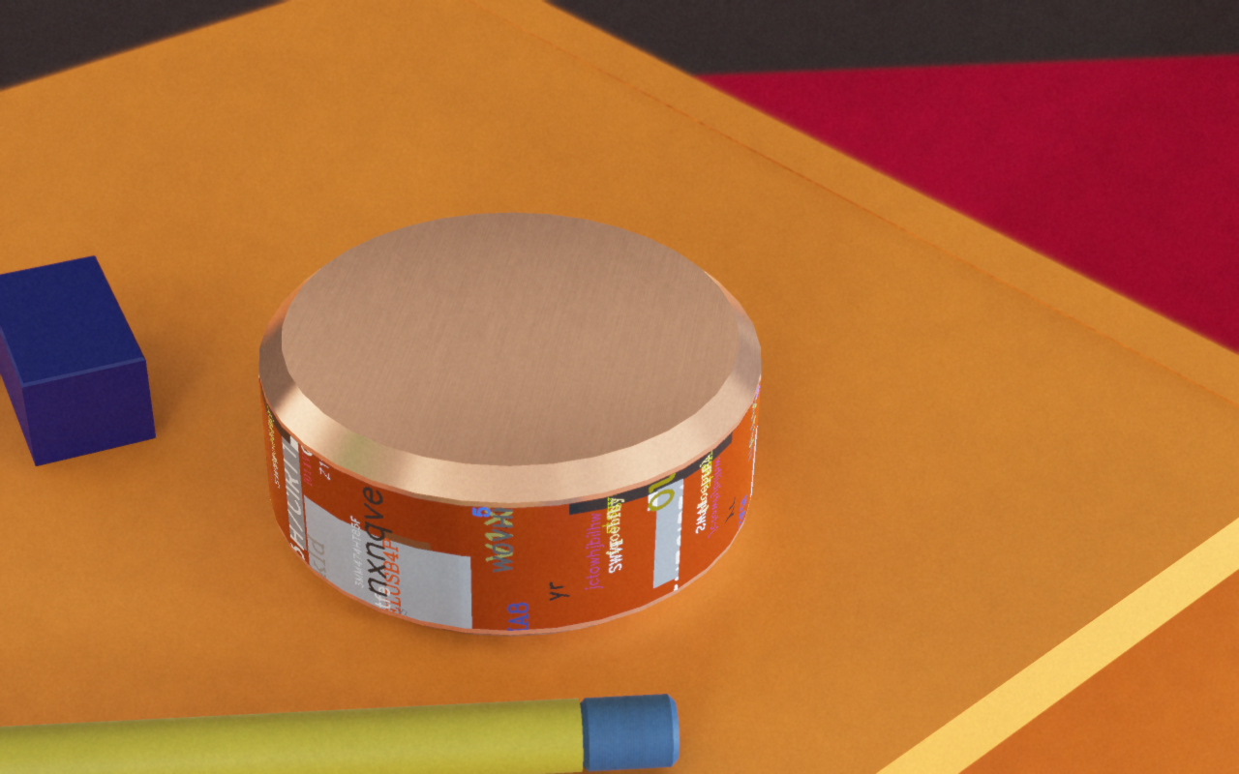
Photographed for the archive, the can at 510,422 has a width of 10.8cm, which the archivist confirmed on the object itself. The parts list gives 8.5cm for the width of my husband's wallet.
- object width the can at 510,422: 10.8cm
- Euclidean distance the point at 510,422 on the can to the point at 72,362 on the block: 12cm
